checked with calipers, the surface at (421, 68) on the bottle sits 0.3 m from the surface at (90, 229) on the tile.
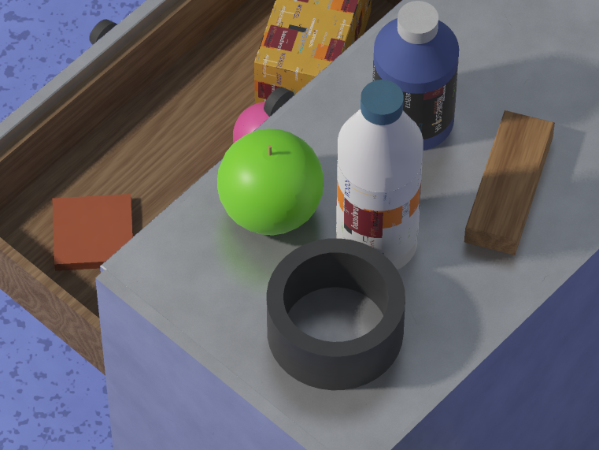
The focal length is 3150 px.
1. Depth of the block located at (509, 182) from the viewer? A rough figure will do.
The camera is 1.9 m from the block located at (509, 182).
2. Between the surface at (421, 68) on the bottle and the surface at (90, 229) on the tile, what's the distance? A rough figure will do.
That's given as 0.3 m.
